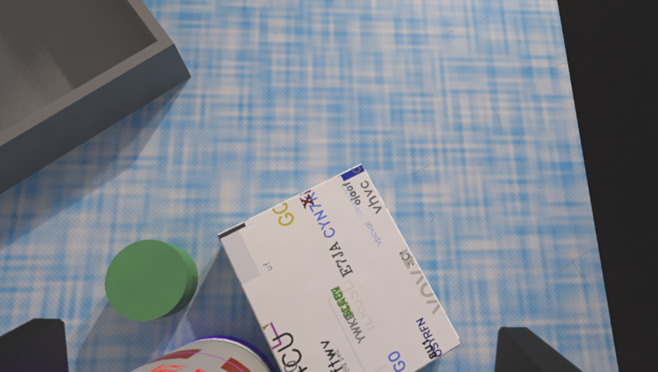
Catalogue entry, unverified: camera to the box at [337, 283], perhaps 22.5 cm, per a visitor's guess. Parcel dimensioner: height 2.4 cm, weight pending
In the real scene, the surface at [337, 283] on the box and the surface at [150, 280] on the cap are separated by 9.2 cm, point to point.
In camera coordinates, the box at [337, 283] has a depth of 21.2 cm.
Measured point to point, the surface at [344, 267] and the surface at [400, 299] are 3.2 cm apart.
